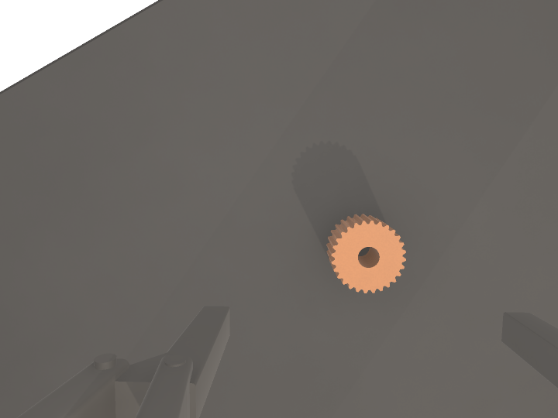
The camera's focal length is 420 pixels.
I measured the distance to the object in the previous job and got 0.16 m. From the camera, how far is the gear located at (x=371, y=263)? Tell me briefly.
Approximately 0.203 m.
